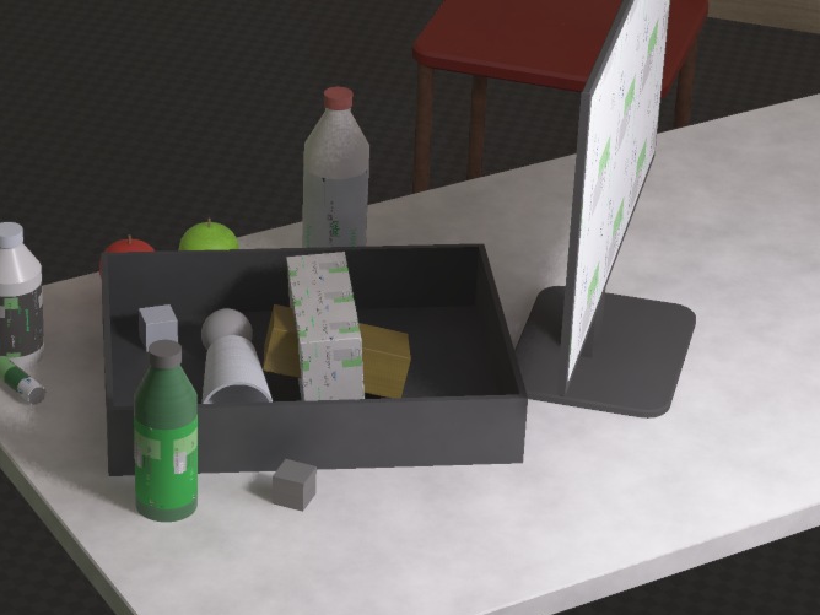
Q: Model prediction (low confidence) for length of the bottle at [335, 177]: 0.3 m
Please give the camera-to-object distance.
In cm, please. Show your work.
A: Physical span ≈ 17.2 cm
Edges: (334, 245), (338, 87)
Span in pixels = sqrt((338 - 334)^2 + (245 - 87)^2) = 158 px
Focal length ≈ 2670 px
Depth = focal length * physical span / span in pixels = 2670 * 17.2 / 158 = 290.7 cm
